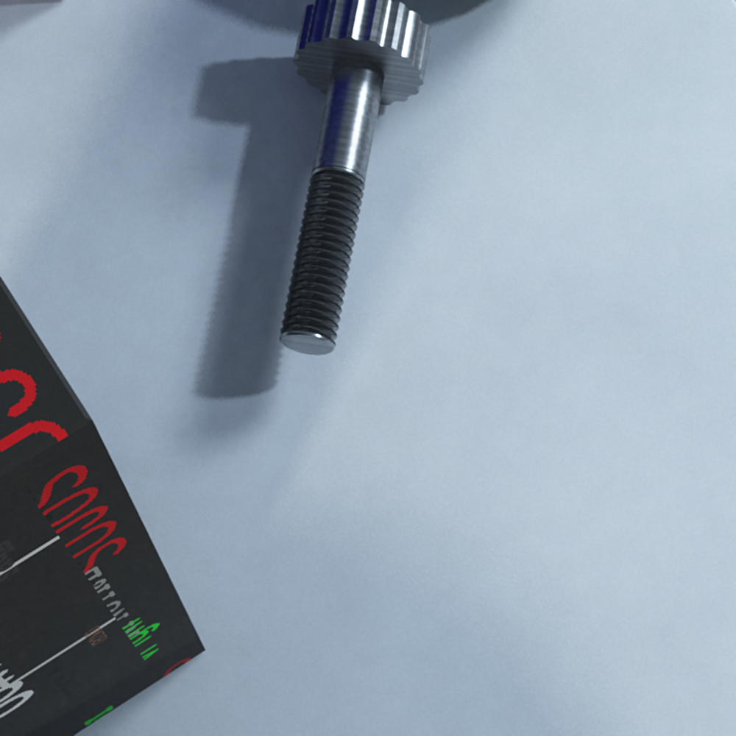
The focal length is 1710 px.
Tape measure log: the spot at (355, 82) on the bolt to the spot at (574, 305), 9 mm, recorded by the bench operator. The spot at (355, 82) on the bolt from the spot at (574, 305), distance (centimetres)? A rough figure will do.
I think there's been a mix-up: it looks like 9cm, not 9 mm.

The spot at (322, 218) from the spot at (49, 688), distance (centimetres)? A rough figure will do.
15cm

